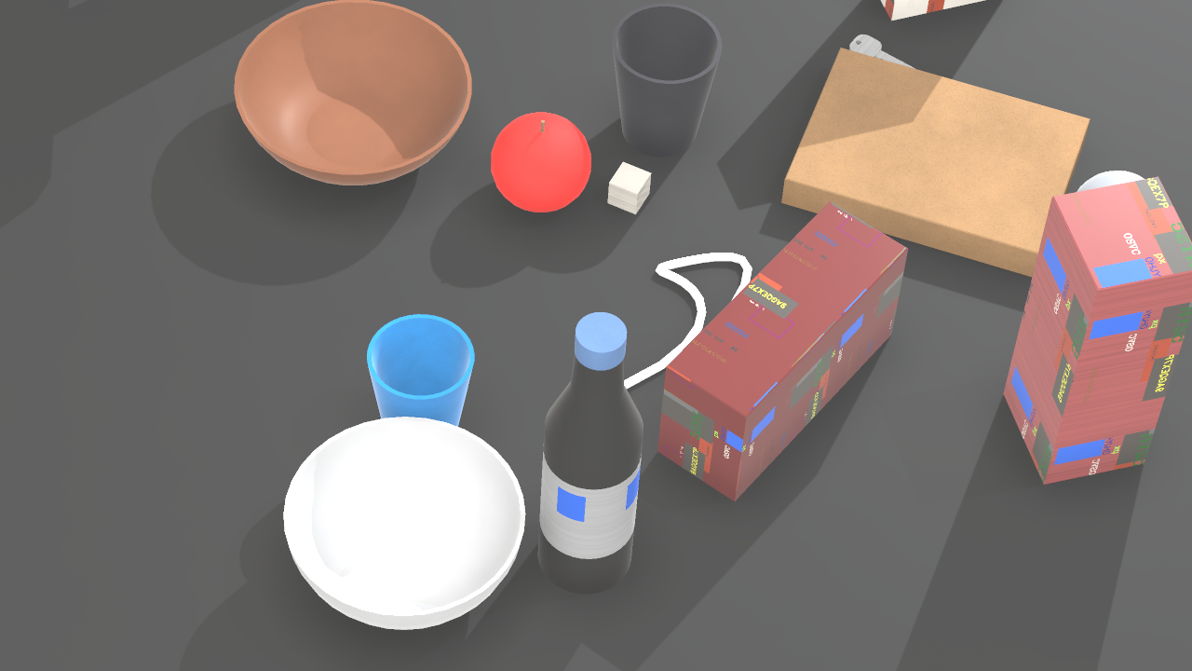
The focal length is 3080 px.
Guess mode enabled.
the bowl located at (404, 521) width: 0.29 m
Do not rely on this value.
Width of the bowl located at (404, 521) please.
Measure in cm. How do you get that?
Depth ≈ 192.3 cm
Edge pixels: (295, 563), (517, 480)
Apparent size = sqrt((517 - 295)^2 + (563 - 480)^2) = 237 px
Physical size = depth * apparent size / focal length = 192.3 * 237 / 3080 = 14.8 cm
